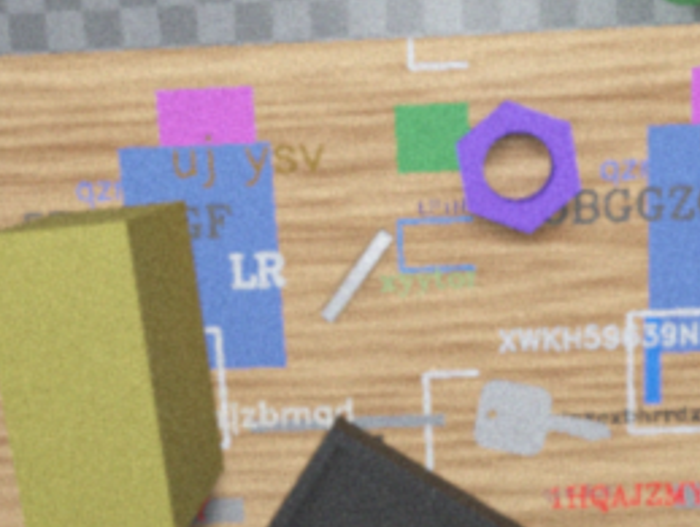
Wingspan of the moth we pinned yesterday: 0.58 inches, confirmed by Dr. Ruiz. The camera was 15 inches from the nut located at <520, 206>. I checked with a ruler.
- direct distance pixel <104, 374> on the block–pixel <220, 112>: 4 inches
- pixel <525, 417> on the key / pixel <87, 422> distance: 6 inches
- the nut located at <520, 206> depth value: 15 inches
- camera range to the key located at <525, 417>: 16 inches
